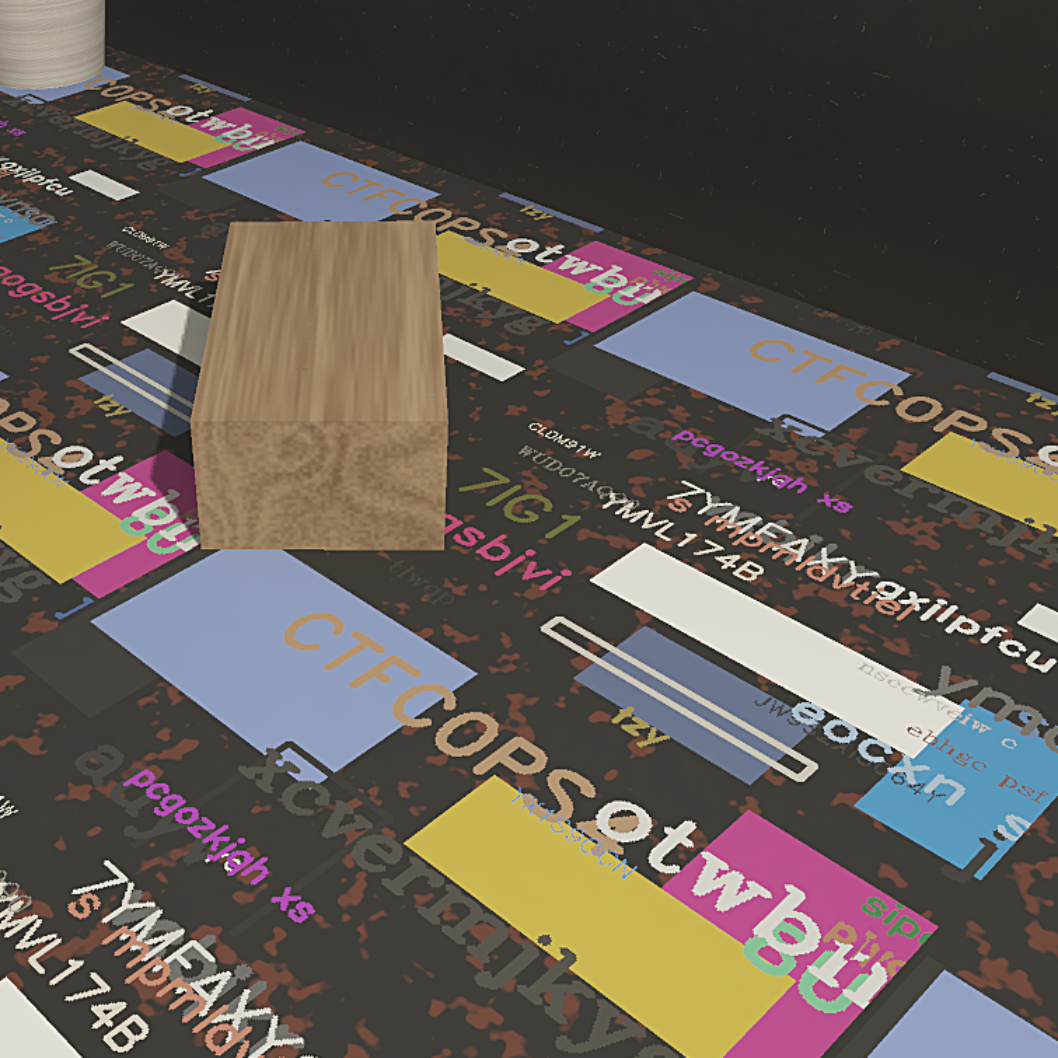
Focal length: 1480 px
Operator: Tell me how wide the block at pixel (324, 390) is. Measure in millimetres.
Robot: 60
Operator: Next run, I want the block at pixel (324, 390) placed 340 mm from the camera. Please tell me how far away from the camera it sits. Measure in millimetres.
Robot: 356
